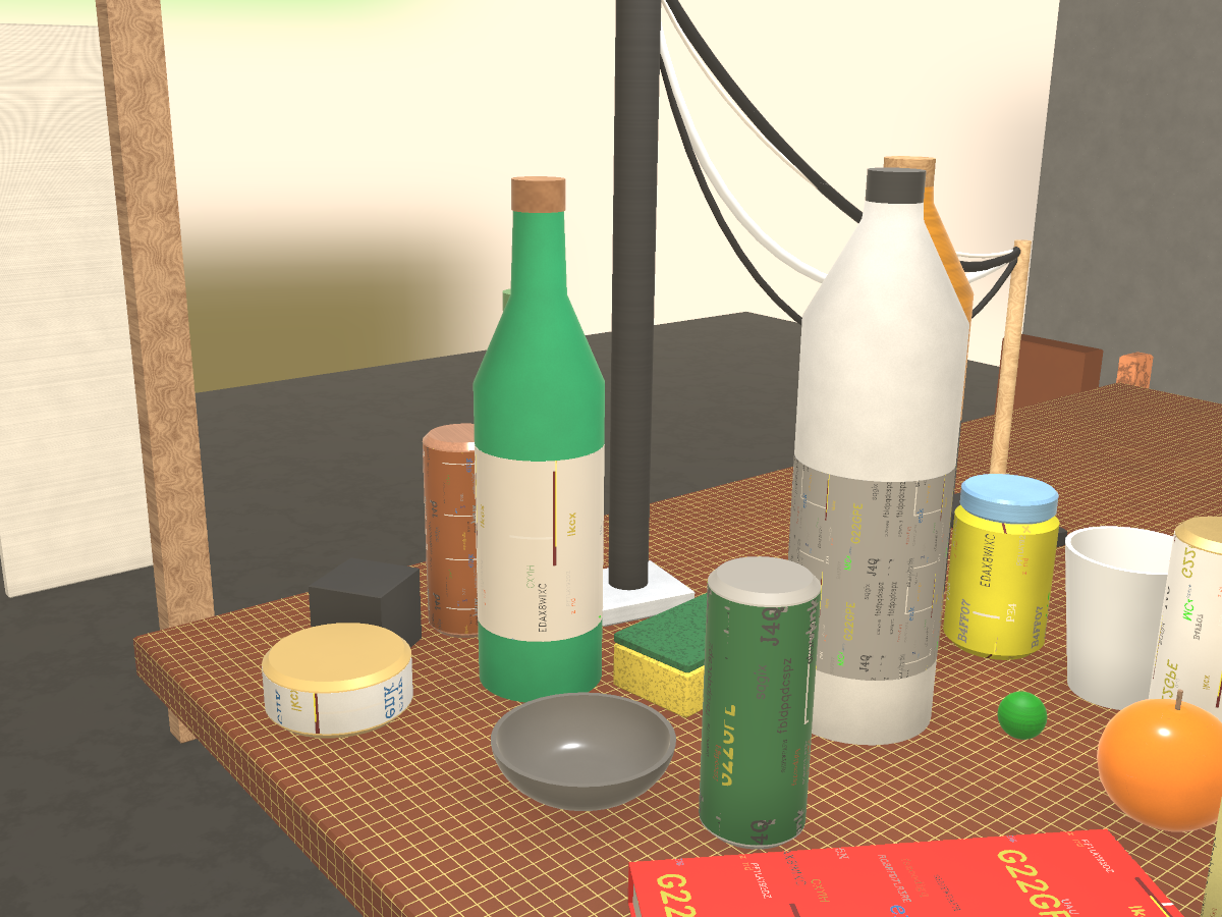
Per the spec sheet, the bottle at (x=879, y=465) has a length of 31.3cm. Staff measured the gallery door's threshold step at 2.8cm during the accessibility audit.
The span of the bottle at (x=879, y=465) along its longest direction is 31.3cm.
